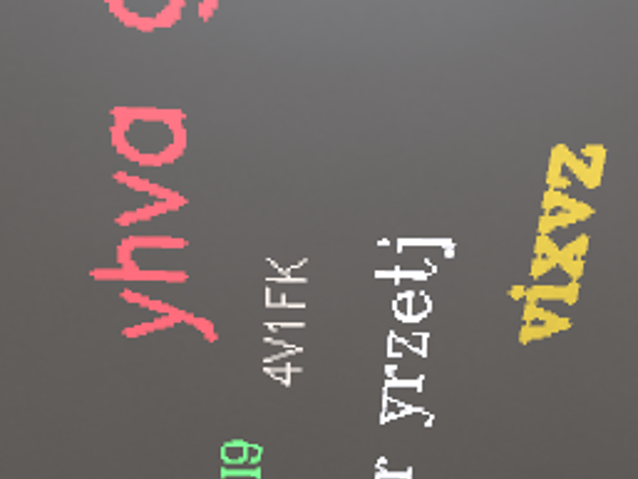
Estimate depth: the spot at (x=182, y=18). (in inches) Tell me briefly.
Its depth is about 3.5 inches.

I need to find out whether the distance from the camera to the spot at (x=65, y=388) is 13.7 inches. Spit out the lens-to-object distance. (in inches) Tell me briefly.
I'd say 4.3 inches.

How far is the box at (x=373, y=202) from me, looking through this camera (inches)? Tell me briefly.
3.9 inches, roughly.

